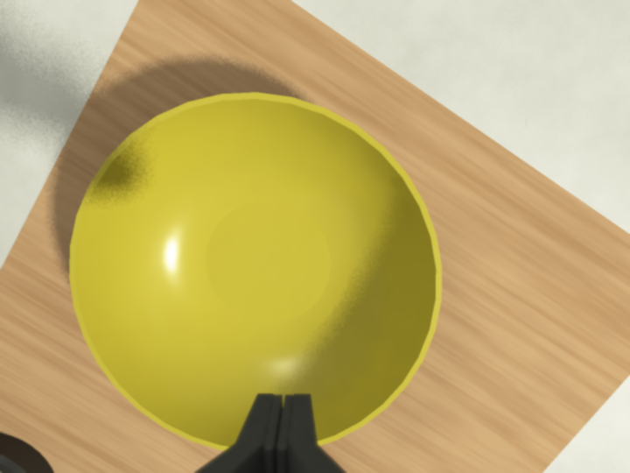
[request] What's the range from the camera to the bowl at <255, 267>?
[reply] 27.3 cm
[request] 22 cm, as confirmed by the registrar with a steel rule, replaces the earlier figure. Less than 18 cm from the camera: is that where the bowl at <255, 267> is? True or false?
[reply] False
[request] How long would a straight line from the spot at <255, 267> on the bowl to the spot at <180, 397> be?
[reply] 7.1 cm
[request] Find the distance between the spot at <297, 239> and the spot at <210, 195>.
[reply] 4.8 cm
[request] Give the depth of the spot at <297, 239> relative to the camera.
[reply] 21.6 cm
